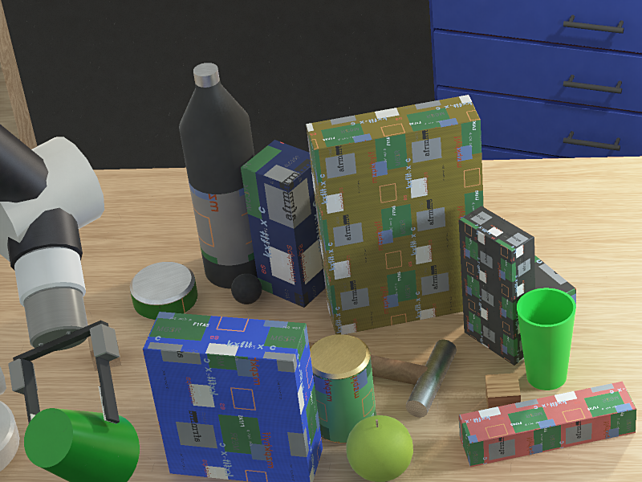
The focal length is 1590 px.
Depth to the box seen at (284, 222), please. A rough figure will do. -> 2 m.
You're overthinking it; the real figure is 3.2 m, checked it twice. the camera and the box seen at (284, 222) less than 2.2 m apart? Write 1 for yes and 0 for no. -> 0
